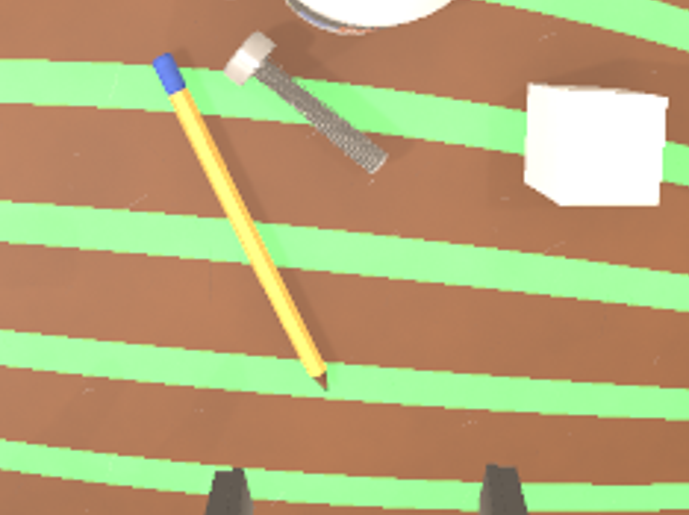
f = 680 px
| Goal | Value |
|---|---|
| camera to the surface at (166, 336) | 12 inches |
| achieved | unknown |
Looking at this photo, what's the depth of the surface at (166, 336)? Depth: 10.4 inches.
